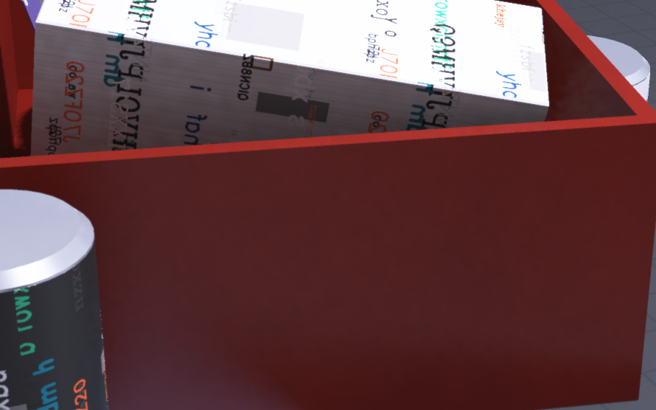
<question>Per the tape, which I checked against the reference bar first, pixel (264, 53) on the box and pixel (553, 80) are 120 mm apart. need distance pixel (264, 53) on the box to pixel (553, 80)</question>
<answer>120 mm</answer>
